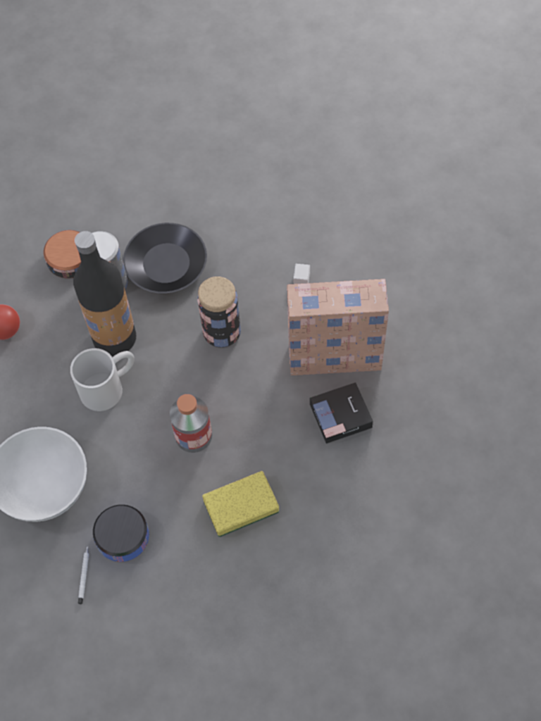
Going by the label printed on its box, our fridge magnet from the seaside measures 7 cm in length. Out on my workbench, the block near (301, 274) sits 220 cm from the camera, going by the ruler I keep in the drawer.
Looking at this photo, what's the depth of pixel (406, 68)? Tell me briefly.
The camera is 247 cm from pixel (406, 68).
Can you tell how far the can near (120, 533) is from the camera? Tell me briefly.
It's 196 cm away.
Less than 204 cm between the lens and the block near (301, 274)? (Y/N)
N.
